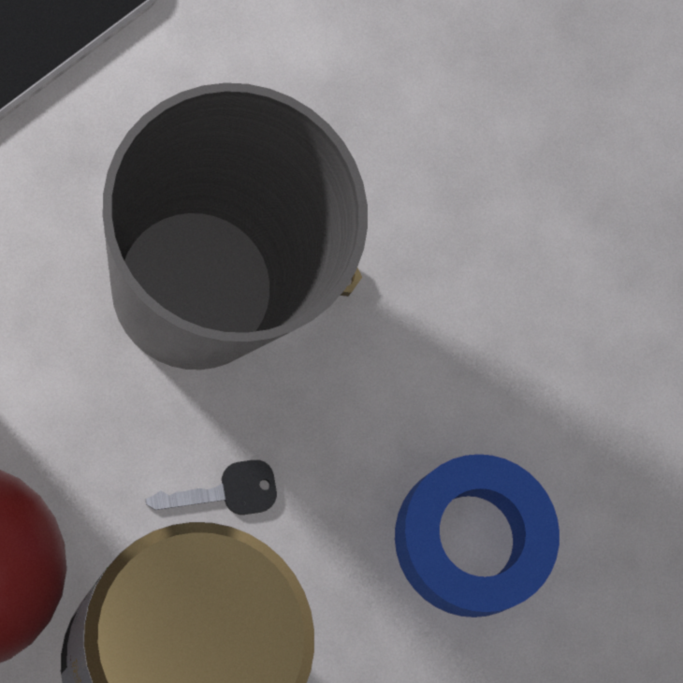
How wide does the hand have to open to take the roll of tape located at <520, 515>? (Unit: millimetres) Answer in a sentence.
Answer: Edge to edge, the roll of tape located at <520, 515> spans 60 millimetres.
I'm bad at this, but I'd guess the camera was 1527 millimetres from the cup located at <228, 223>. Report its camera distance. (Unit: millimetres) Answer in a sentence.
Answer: The cup located at <228, 223> sits 921 millimetres from the camera.
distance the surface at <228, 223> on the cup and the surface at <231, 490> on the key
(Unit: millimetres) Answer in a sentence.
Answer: Measured point to point, the surface at <228, 223> on the cup and the surface at <231, 490> on the key are 101 millimetres apart.
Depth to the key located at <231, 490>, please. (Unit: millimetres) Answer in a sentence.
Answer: The key located at <231, 490> has a depth from the camera of 896 millimetres.
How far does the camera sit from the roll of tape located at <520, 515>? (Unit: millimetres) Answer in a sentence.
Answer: The depth of the roll of tape located at <520, 515> is 892 millimetres.
